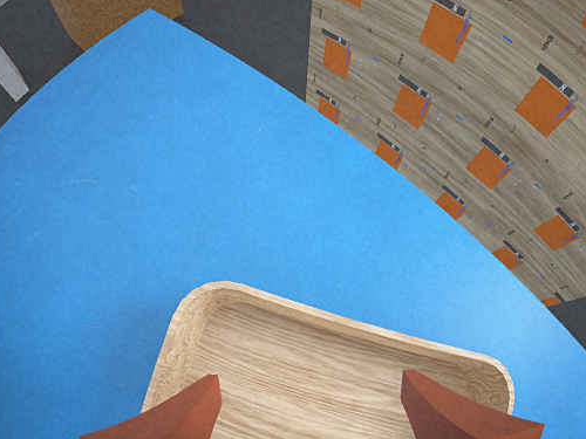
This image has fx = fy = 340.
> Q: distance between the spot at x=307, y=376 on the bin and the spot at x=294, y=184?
~12.2 cm.
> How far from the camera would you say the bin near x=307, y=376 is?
~17.6 cm.
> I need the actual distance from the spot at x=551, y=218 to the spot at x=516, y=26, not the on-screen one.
~33.5 cm.
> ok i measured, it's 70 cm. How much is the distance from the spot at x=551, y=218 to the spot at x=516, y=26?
70 cm.
